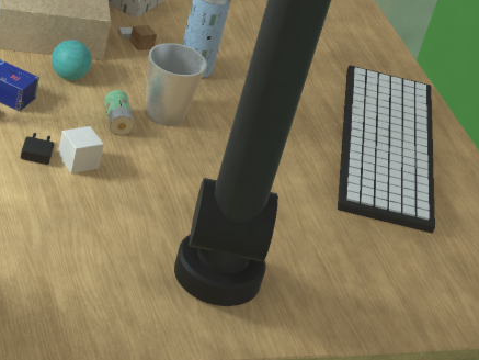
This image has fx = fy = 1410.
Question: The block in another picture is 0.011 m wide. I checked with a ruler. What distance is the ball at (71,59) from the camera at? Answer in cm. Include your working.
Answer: Real span ≈ 5.3 cm
Endpoints: (52, 59), (90, 59)
Apparent span = 90 − 52 = 38 px
Distance from the camera = focal length × real span / apparent span = 1410 × 5.3 / 38 = 196.7 cm
